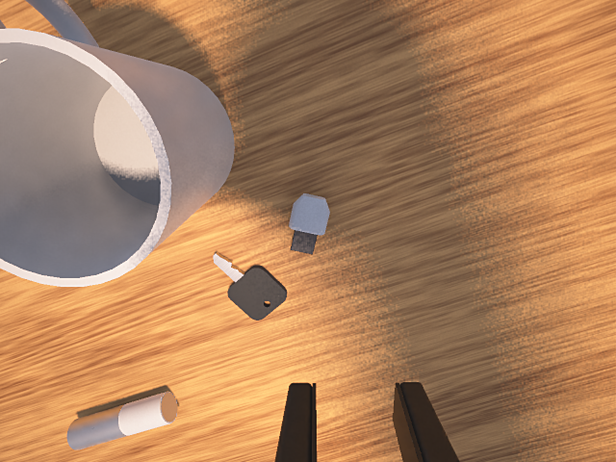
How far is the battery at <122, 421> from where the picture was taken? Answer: Approx. 215 mm
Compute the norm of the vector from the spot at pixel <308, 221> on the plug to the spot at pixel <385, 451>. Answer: Approx. 174 mm
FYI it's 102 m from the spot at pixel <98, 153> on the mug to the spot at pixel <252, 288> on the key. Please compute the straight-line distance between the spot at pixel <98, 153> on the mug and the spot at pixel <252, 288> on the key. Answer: About 102 mm, going by the photo. Is 102 m a typo?
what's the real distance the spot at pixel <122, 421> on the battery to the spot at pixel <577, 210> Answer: Approx. 280 mm
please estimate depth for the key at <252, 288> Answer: Approx. 199 mm
